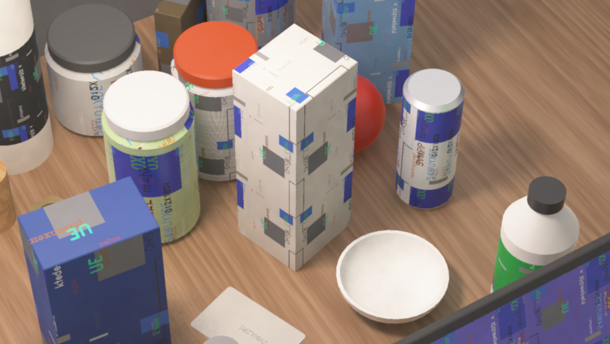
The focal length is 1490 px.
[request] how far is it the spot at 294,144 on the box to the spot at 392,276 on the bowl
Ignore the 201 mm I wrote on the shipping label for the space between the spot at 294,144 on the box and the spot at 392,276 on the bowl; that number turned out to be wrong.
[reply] 181 mm
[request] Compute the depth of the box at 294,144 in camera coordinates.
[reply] 1198 mm
